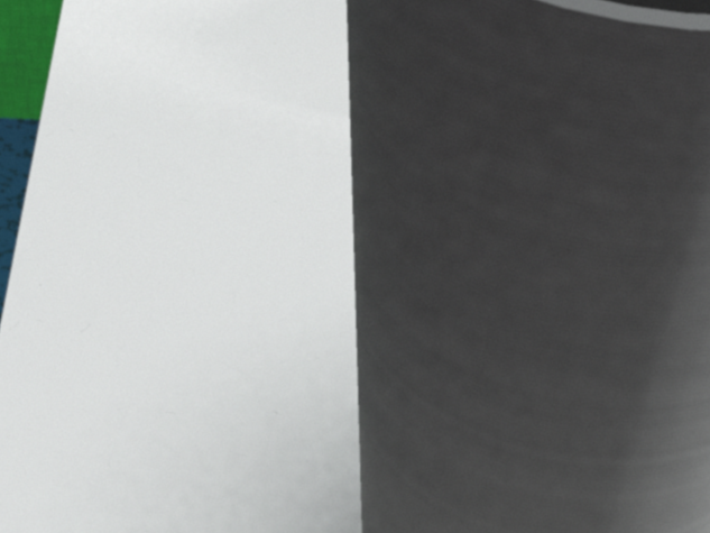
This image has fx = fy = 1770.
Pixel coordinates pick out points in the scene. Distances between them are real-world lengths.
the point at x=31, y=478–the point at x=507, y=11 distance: 0.124 m
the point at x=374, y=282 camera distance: 0.199 m
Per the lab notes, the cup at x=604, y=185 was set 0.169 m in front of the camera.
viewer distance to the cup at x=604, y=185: 0.169 m
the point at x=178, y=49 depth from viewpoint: 0.355 m
